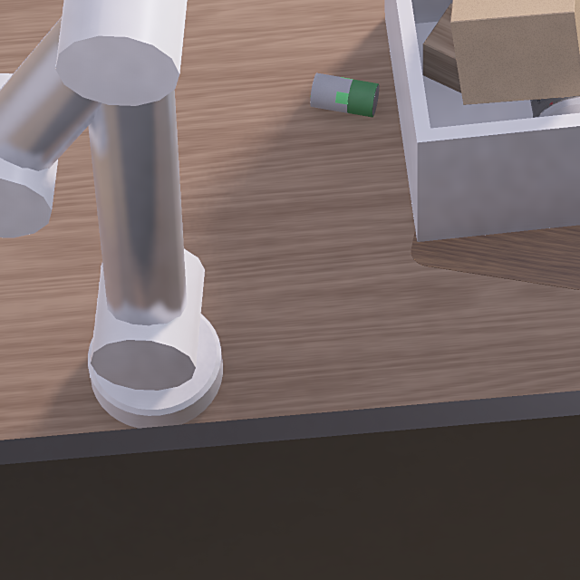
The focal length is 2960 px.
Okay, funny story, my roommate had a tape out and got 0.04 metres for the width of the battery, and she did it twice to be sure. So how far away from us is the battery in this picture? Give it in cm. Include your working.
True size ~ 4.0 cm (from the question)
Endpoints: (341, 112), (347, 78)
Apparent size = sqrt((347 - 341)**2 + (112 - 78)**2) = 35 px
Depth = focal length * true size / apparent size = 2960 * 4.0 / 35 = 338.3 cm
